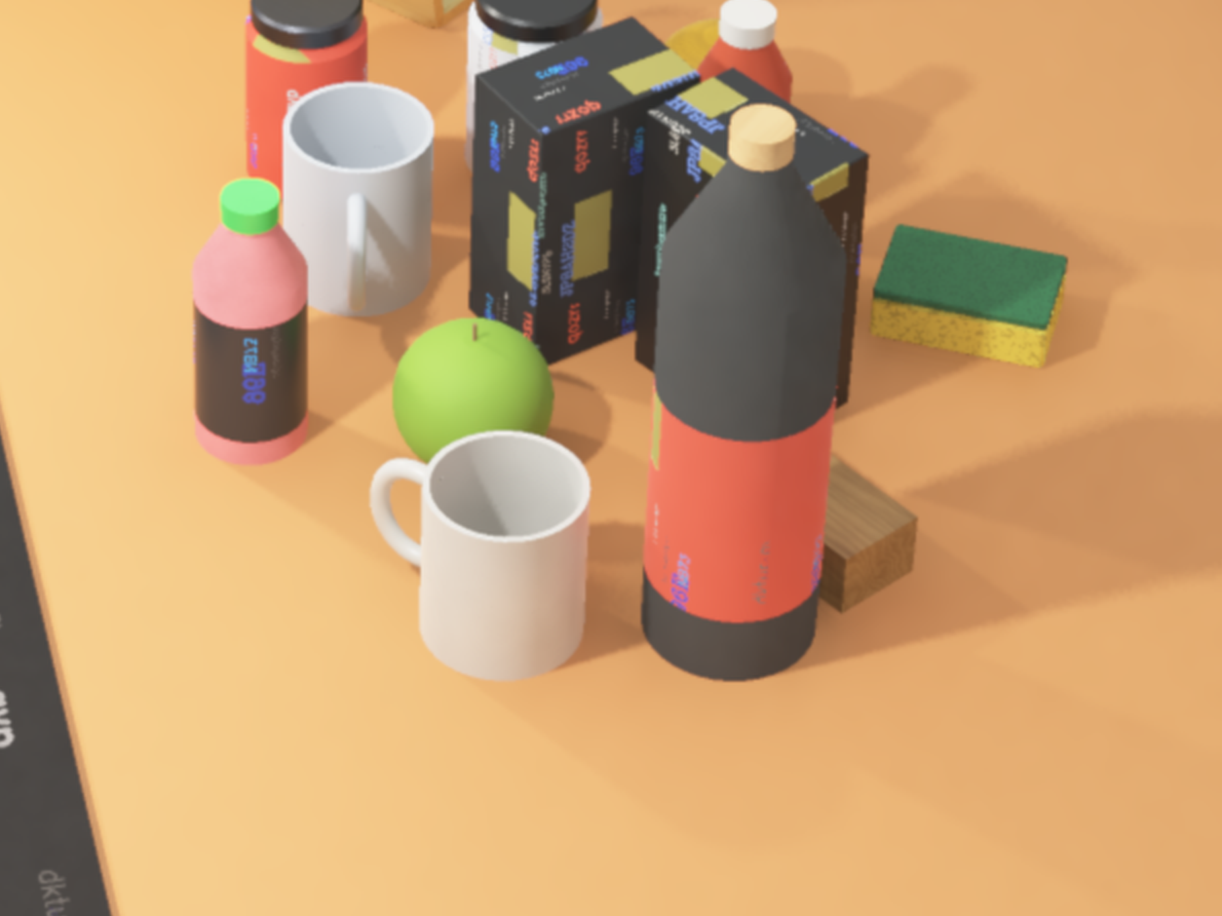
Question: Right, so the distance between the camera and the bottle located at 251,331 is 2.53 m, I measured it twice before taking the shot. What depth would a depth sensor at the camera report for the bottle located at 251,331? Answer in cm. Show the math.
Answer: Distance from the camera = 253.0 cm (as stated)
Answer: 253.0 cm
